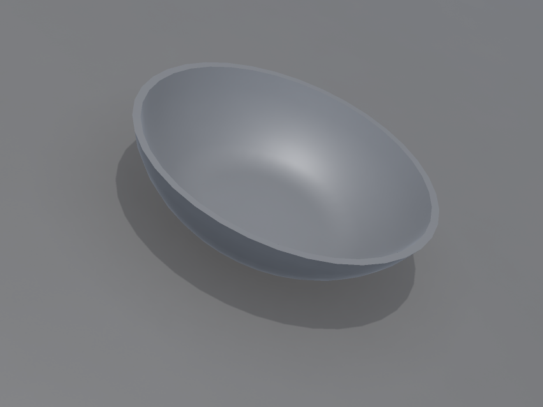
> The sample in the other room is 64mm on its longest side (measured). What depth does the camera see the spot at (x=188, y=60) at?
556mm
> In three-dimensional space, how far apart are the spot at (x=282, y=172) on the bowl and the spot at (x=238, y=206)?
36mm
